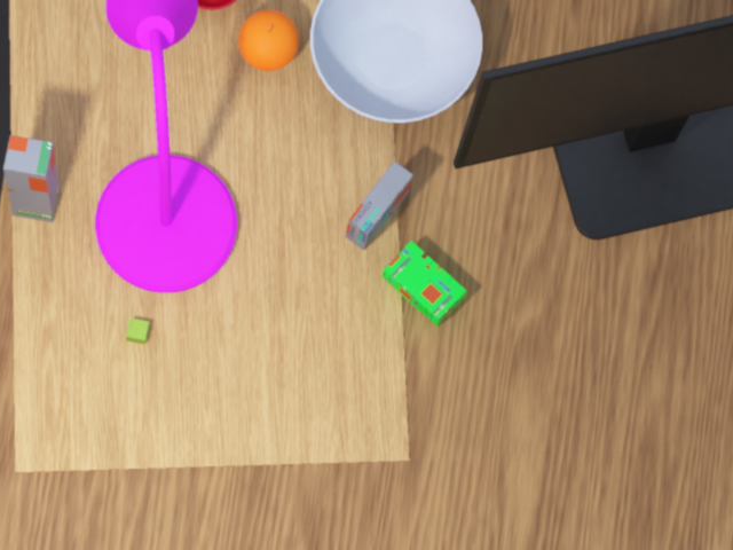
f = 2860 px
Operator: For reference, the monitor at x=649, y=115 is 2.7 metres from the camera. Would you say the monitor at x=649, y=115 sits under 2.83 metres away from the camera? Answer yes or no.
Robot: yes
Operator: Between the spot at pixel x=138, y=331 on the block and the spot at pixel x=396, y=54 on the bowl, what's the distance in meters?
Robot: roughly 0.39 metres
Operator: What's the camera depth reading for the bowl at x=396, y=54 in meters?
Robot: roughly 2.86 metres
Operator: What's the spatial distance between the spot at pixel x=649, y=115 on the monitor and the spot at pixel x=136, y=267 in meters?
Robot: roughly 0.52 metres
